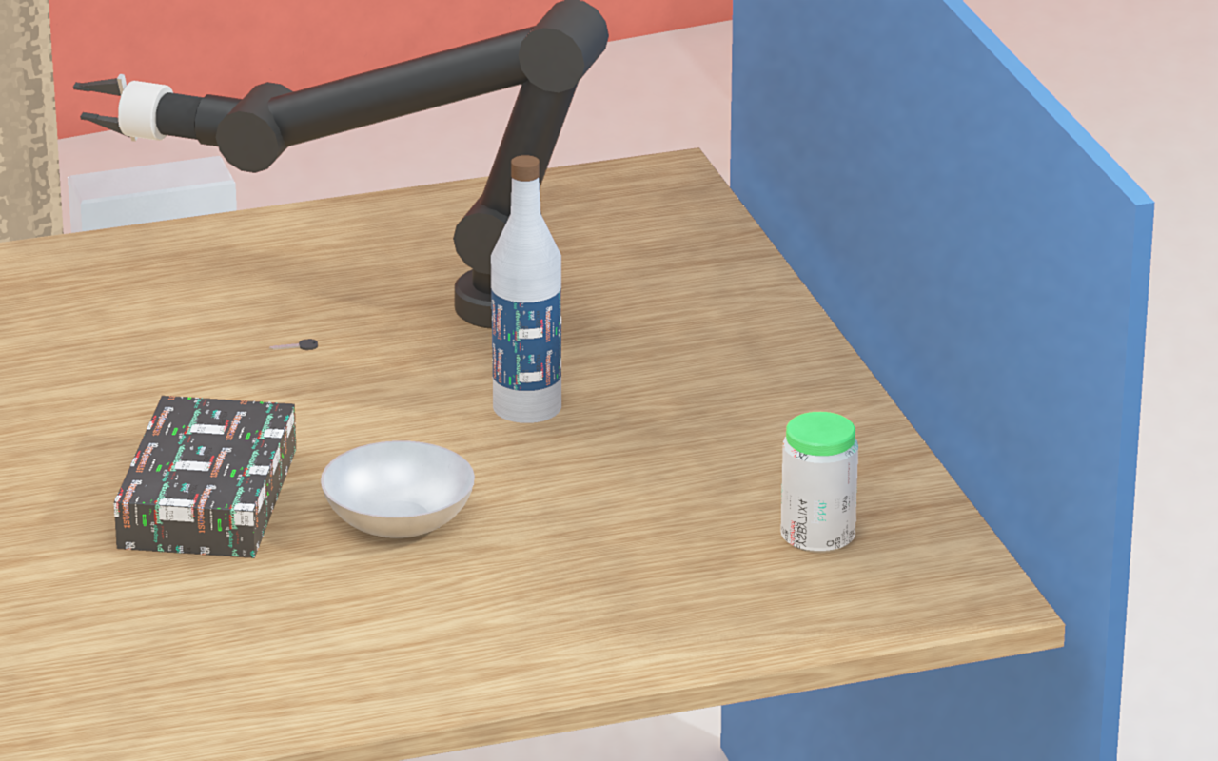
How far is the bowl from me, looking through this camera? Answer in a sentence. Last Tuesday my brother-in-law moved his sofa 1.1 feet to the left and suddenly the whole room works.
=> I'd estimate 15.5 feet.
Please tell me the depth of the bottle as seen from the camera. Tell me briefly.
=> Maybe 15.7 feet.
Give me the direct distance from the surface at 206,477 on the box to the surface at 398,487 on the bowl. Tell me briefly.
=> Around 0.7 feet, point to point.
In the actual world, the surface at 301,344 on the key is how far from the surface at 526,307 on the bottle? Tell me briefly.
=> Close to 1.1 feet.
